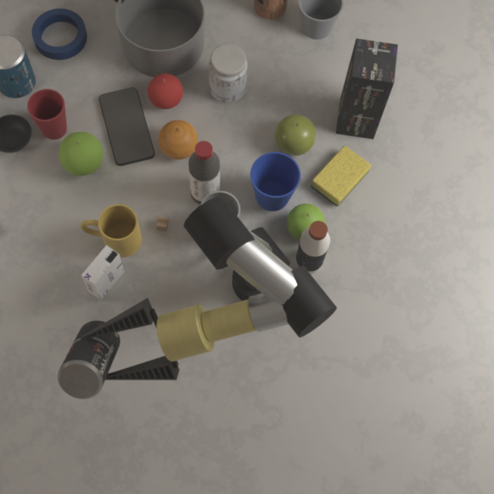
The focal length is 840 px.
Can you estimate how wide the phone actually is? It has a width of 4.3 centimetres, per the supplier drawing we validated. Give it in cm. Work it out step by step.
Actual span = 4.3 cm (your figure)
So the width is 4.3 cm.
